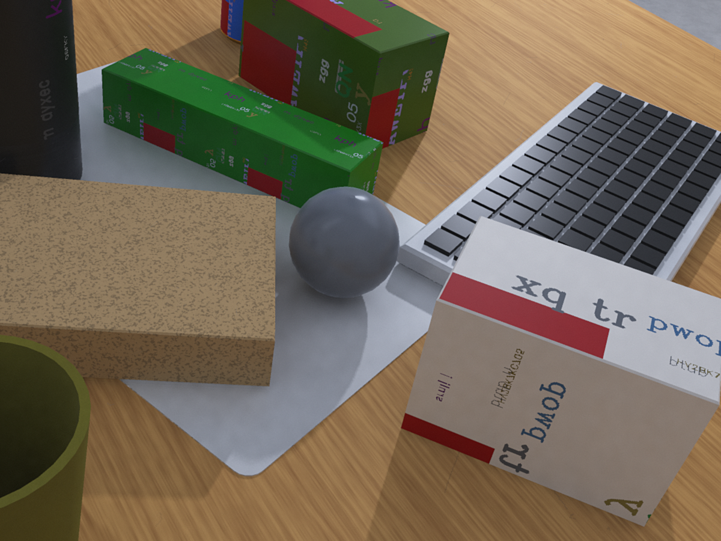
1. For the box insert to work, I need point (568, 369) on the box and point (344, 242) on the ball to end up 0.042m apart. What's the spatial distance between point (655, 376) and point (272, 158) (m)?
0.259
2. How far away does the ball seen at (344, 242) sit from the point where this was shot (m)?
0.404
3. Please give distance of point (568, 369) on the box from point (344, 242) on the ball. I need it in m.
0.128
